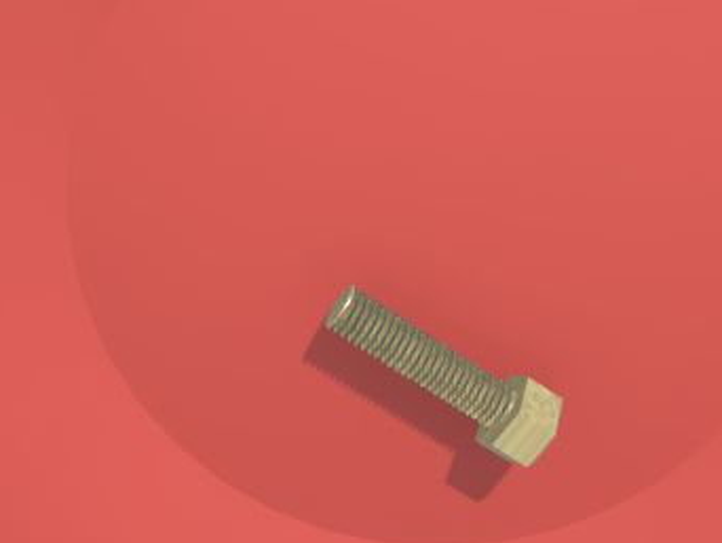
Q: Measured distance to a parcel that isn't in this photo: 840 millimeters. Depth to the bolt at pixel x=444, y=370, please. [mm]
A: around 148 millimetres
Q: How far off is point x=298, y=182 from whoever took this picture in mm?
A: around 147 millimetres
